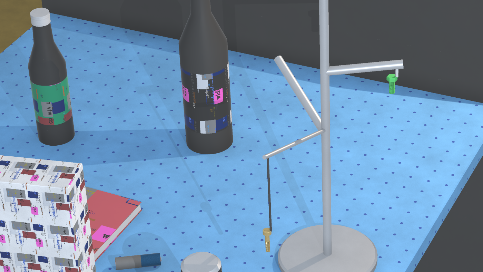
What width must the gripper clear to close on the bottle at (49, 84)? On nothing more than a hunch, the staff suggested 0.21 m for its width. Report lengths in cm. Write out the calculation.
Distance from the camera ≈ 234.7 cm
Endpoints: (29, 79), (67, 74)
Apparent span = √((67 - 29)² + (79 - 74)²) = 38 px
Focal length ≈ 1470 px
Physical span = distance from the camera · apparent span / focal length = 234.7 · 38 / 1470 = 6.1 cm
